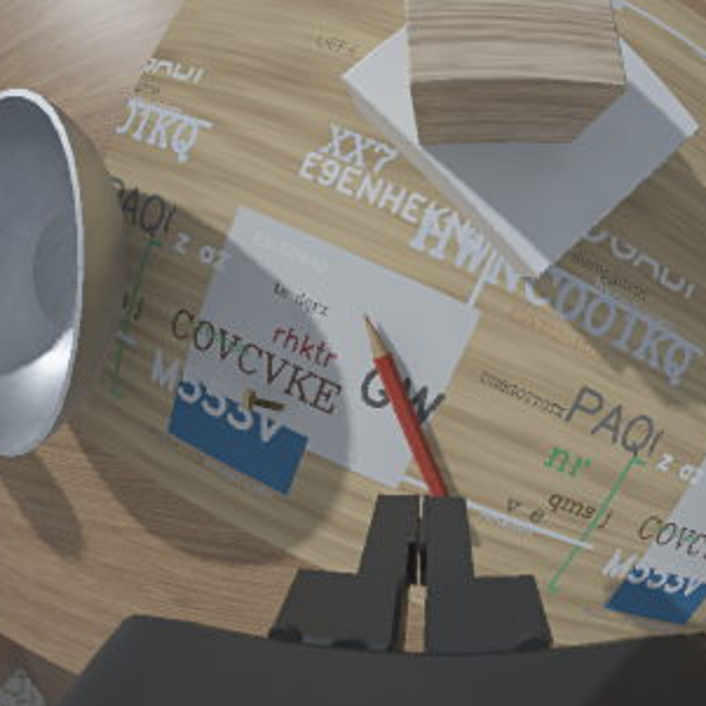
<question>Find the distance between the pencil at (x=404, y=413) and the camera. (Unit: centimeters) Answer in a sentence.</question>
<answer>I'd say 18.7 centimeters.</answer>
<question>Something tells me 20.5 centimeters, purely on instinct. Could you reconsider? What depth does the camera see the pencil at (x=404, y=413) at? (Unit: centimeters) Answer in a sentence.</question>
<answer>I'd say 18.7 centimeters.</answer>
